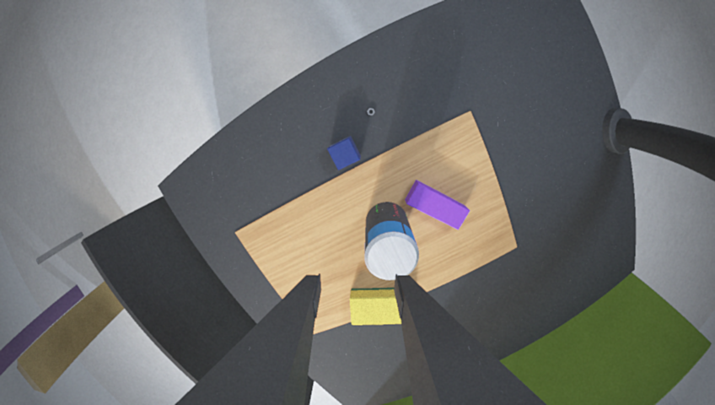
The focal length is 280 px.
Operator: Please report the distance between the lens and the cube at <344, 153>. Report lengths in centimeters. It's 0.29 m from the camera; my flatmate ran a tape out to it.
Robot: Using the given value, 29 centimetres.
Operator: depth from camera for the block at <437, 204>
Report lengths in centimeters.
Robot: It's 30.9 centimetres away.
